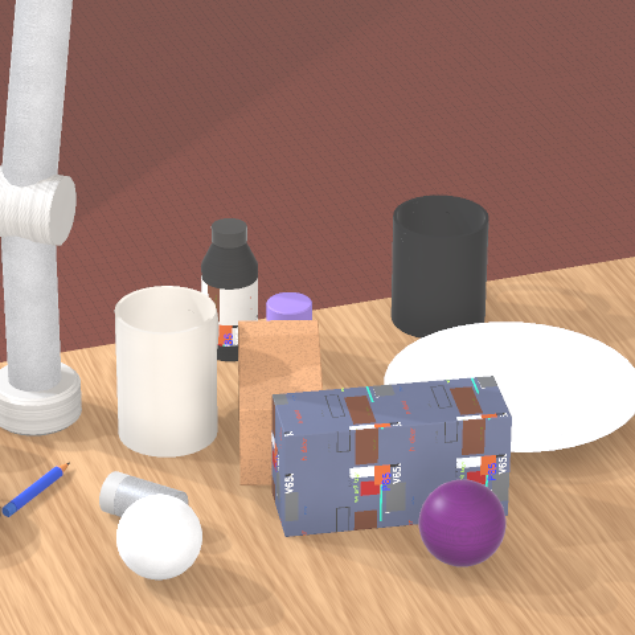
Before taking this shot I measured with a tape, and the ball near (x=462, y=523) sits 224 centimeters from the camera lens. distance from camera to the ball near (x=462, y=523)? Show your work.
Distance from the camera = 224.0 cm, as given
Answer: 224.0 cm
